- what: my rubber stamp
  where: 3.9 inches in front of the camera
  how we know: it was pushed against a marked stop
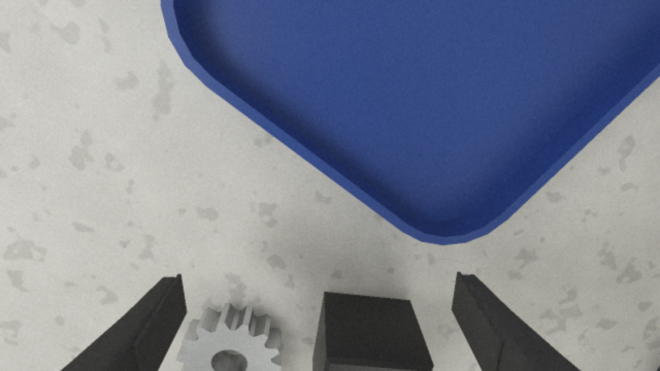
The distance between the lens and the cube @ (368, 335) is 4.7 inches.
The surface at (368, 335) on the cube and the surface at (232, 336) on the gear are 1.9 inches apart.
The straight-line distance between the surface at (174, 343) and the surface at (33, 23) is 4.6 inches.
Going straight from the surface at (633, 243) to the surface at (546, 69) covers 3.1 inches.
